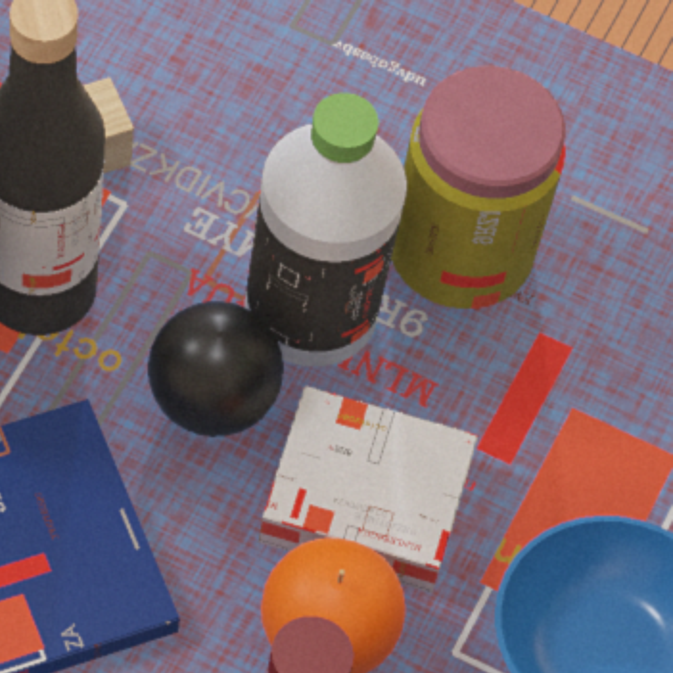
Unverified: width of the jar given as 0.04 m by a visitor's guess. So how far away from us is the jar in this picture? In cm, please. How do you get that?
Real size ≈ 7.2 cm
Edges: (405, 166), (549, 207)
Size in pixels = √((549 − 405)² + (207 − 166)²) = 150 px
Focal length ≈ 2910 px
Distance = focal length × real size ÷ size in pixels = 2910 × 7.2 ÷ 150 = 139.7 cm
